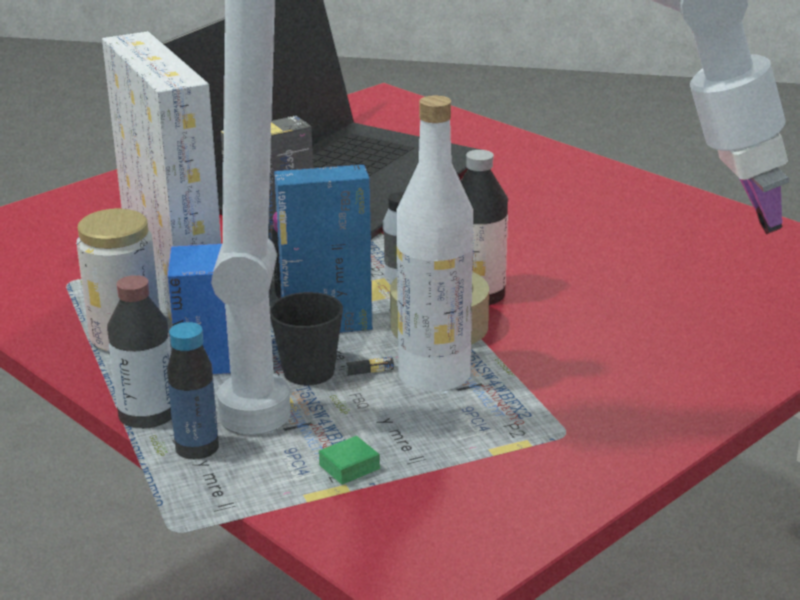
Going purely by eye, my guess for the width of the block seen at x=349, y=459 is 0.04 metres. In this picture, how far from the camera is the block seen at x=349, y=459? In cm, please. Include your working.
Real size ≈ 4.9 cm
Edge pixels: (325, 469), (374, 450)
Size in pixels = sqrt((374 - 325)^2 + (469 - 450)^2) = 53 px
Focal length ≈ 1350 px
Distance = focal length * real size / size in pixels = 1350 * 4.9 / 53 = 124.8 cm
